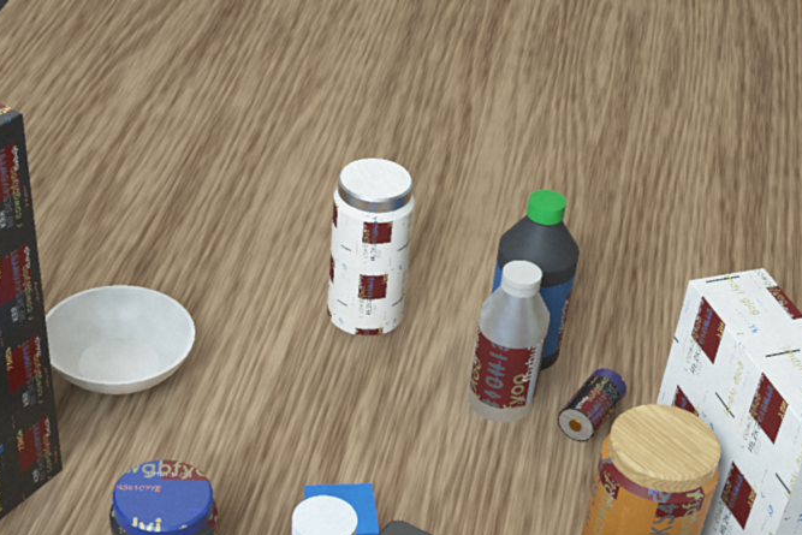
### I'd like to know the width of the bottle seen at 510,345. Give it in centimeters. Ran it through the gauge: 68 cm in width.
Roughly 5.2 cm. The 68 cm figure must have the wrong number or unit.

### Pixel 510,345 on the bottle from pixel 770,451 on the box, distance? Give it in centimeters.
26.6 cm.

